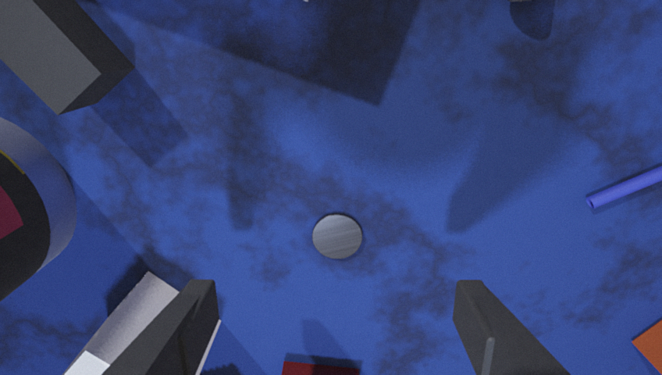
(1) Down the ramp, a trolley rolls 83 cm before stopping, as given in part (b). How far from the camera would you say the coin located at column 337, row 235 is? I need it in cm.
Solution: Roughly 15 cm
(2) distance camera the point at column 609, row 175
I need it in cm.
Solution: Roughly 14 cm
